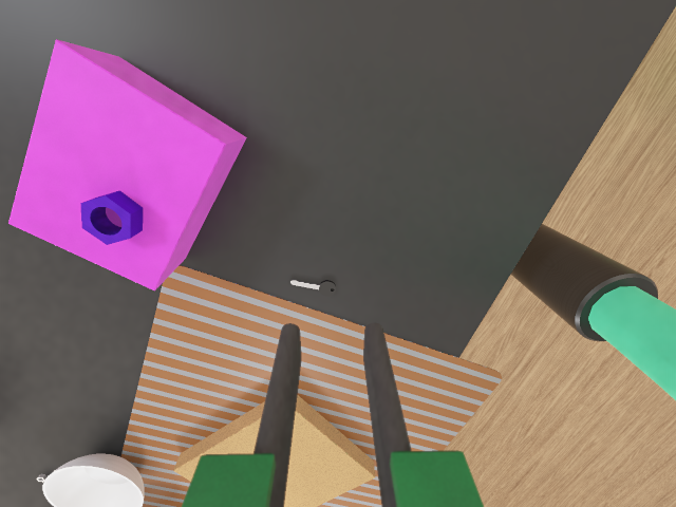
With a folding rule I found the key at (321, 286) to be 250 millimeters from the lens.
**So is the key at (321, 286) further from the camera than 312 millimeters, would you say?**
No

